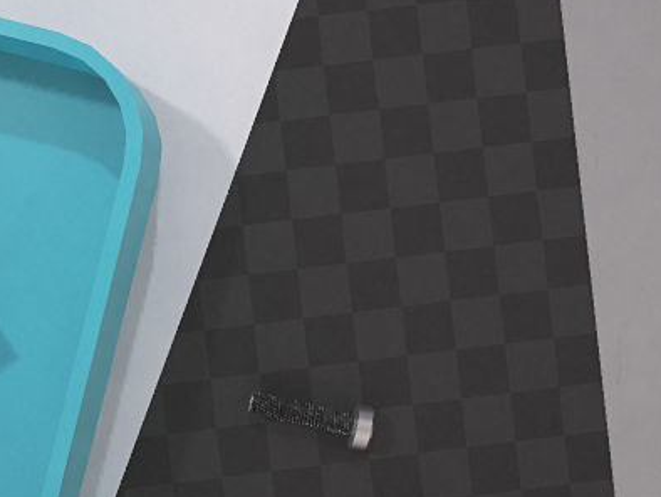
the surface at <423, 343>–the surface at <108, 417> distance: 11.5 cm.
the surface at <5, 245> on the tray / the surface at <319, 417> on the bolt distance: 12.4 cm.
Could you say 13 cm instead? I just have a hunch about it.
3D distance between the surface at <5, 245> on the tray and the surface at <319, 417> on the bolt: 12.4 cm.
